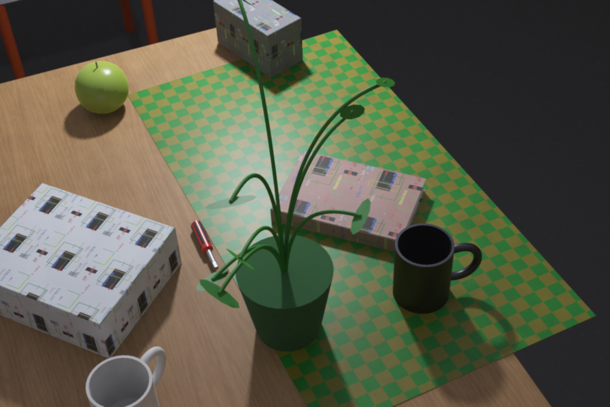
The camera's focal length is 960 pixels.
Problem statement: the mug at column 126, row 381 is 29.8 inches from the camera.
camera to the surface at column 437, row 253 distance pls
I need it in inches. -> 32.9 inches
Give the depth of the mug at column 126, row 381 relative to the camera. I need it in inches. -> 29.8 inches
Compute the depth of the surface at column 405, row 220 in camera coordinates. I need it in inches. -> 34.9 inches
